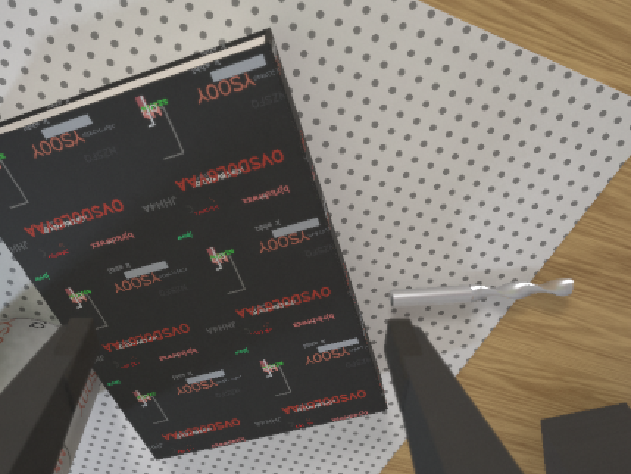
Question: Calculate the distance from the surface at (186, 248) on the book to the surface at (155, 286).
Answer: 0.026 m

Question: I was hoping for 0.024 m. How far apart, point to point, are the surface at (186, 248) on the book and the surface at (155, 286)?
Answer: 0.026 m

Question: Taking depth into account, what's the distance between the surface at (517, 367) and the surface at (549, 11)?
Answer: 0.195 m

